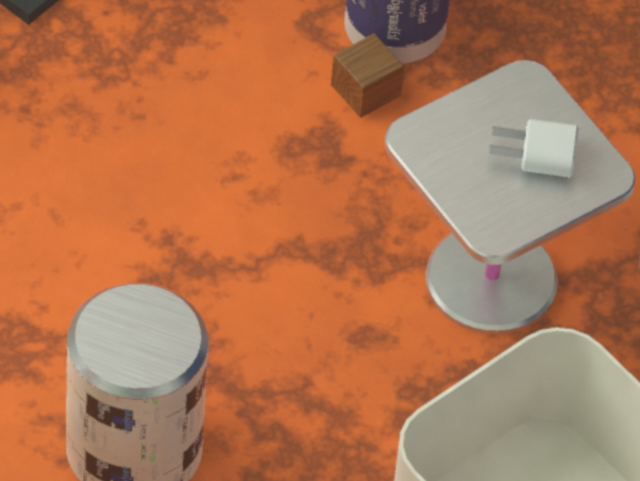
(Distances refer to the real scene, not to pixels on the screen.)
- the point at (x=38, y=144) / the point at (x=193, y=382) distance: 0.27 m
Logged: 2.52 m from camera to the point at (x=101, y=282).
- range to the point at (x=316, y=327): 2.51 m
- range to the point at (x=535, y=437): 2.47 m
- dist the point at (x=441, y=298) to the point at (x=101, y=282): 0.2 m
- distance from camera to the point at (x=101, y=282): 2.52 m
